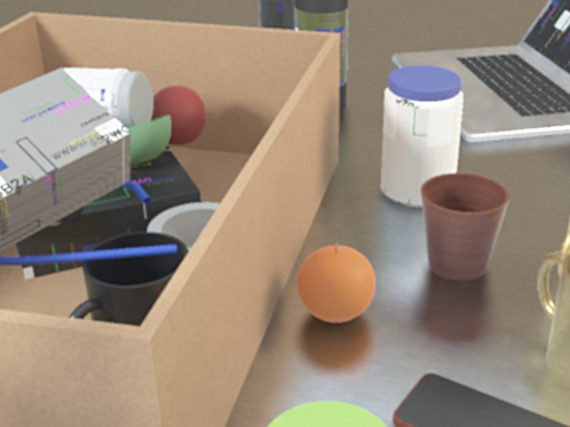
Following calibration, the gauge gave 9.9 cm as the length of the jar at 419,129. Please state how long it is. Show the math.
Physical size = 9.9 cm (given)
So the length is 9.9 cm.
